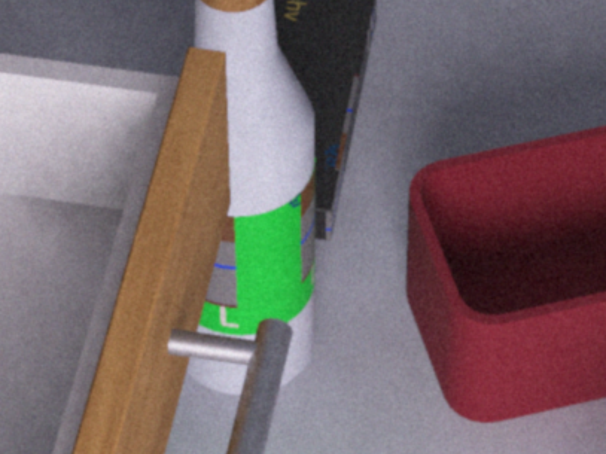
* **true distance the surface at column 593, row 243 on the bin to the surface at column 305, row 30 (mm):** 168
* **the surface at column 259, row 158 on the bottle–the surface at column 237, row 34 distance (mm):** 59
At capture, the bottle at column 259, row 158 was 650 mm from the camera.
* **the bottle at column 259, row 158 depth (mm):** 650
